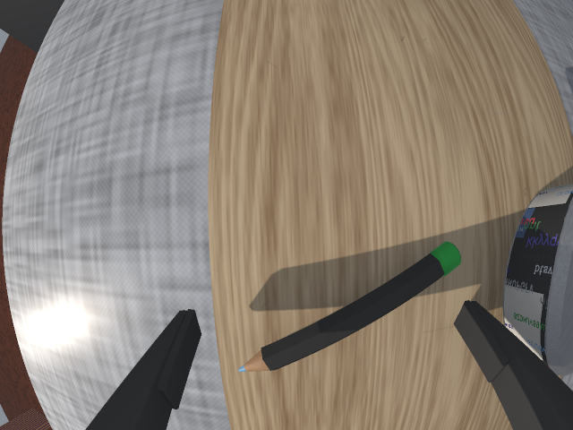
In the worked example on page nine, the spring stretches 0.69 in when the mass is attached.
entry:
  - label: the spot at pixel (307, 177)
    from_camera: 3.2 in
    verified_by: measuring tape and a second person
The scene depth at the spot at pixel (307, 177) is 3.2 in.
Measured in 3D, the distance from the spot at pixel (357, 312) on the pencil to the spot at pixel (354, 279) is 0.5 in.
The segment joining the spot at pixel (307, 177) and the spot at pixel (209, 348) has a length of 2.8 in.
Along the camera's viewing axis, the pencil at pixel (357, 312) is 2.7 in out.
